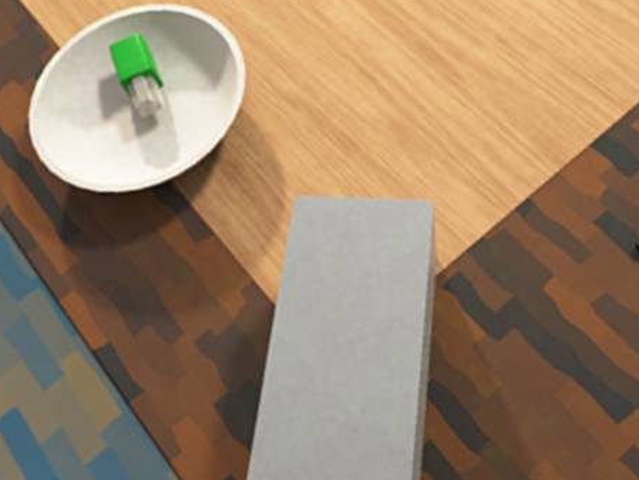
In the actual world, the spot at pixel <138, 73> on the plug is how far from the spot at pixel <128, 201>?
Approximately 6 centimetres

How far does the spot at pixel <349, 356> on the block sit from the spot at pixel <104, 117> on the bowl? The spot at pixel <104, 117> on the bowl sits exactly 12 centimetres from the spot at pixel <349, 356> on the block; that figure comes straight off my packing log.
12 centimetres

